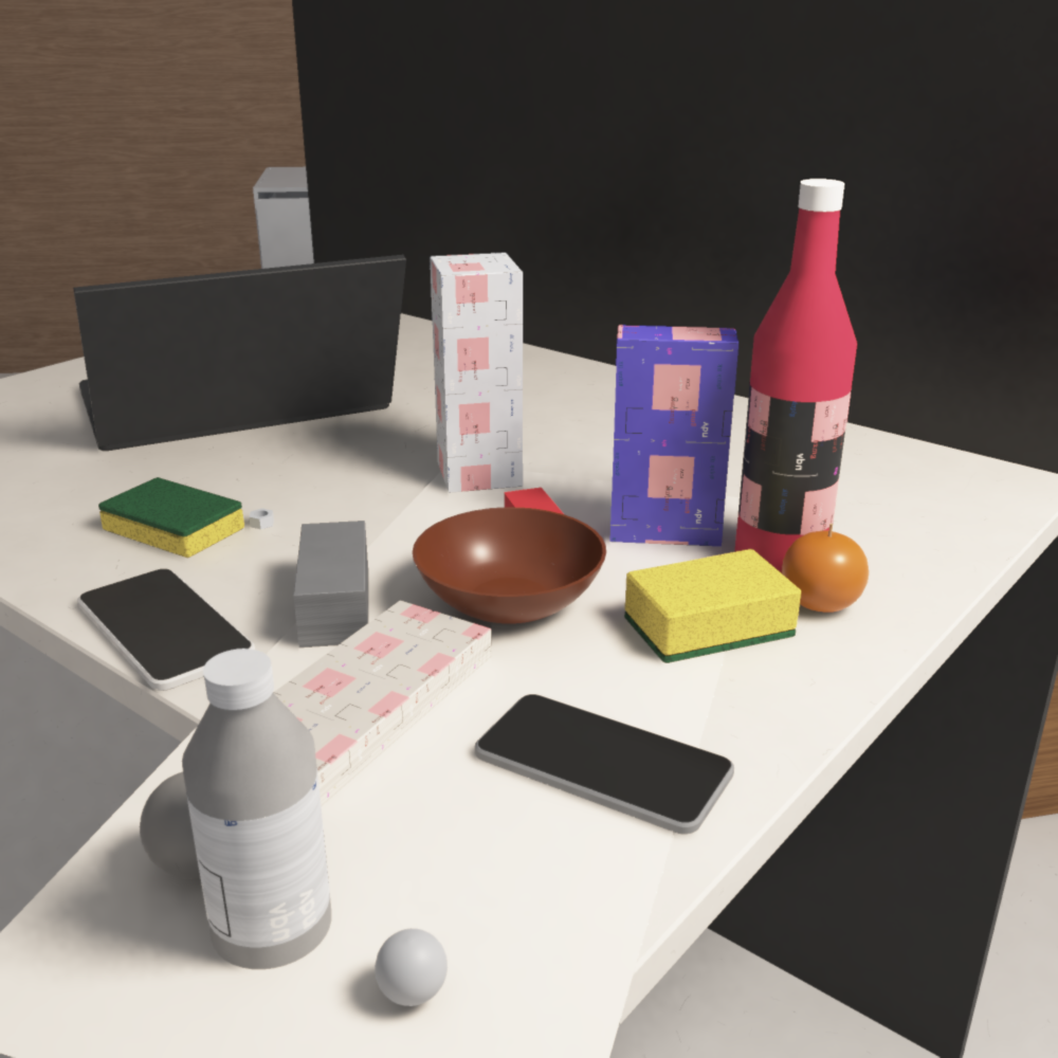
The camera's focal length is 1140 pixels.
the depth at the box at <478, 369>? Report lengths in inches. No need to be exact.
roughly 40 inches
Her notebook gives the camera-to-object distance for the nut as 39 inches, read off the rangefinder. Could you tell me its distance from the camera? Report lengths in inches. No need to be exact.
39 inches
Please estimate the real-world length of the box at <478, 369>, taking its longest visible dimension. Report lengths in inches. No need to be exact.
roughly 8 inches
